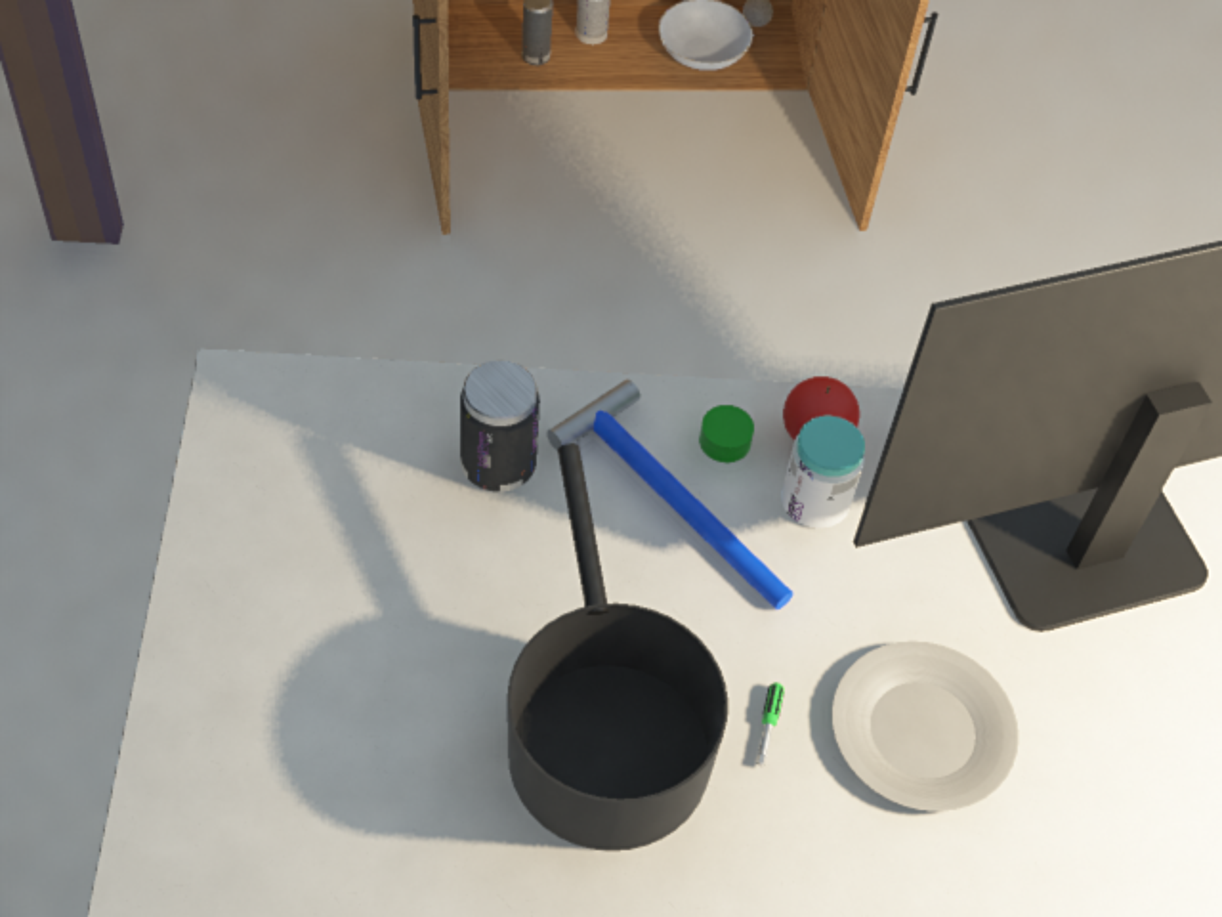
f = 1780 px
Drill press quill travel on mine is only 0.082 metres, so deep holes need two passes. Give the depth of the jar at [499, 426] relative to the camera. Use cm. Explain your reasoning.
Real size ≈ 7.6 cm
Opposite edges: (461, 426), (537, 426)
Apparent size = 537 - 461 = 76 px
Distance = focal length * real size / apparent size = 1780 * 7.6 / 76 = 178.0 cm
